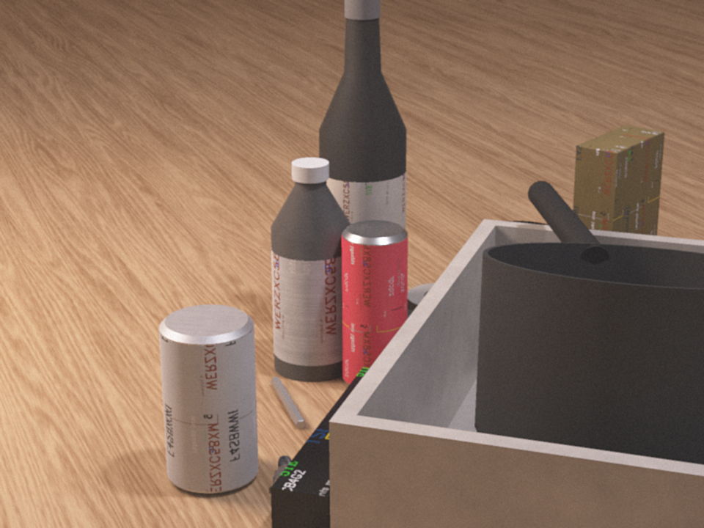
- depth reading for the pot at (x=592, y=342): 817 millimeters
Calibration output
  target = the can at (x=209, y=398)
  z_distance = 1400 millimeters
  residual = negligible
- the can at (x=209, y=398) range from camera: 1400 millimeters
